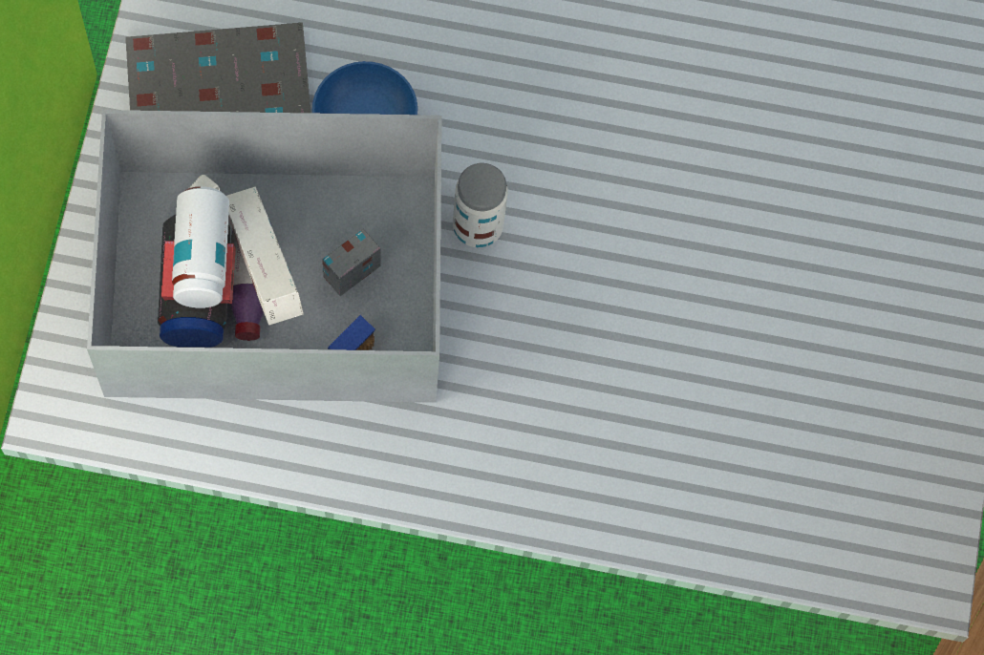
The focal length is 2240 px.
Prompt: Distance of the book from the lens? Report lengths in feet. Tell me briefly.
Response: The depth is 9.3 feet.

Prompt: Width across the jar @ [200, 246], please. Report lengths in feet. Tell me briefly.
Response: Roughly 0.2 feet.

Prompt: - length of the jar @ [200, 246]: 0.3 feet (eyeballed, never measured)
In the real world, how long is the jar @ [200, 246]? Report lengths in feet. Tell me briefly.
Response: I make the jar @ [200, 246] about 0.5 feet.

